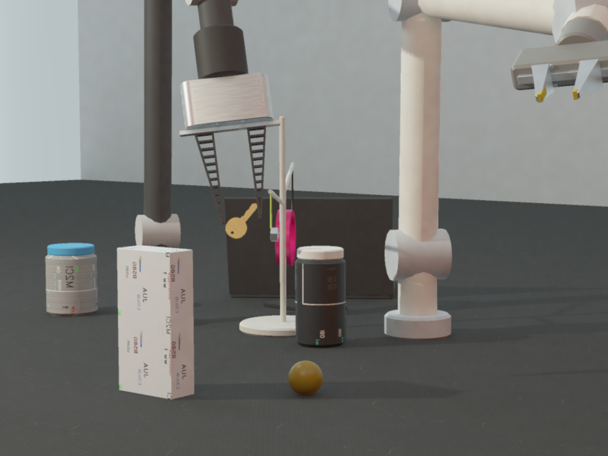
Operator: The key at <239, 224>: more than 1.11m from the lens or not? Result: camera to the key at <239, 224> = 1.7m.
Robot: Yes
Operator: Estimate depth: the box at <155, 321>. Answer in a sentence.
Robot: The depth is 1.61m.
